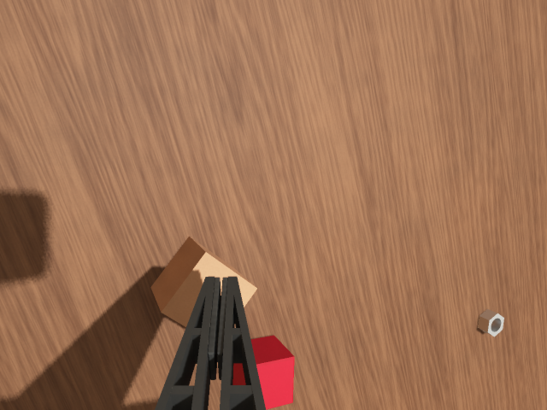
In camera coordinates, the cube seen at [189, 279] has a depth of 17 cm.
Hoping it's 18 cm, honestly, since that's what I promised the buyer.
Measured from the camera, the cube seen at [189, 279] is 17 cm away.
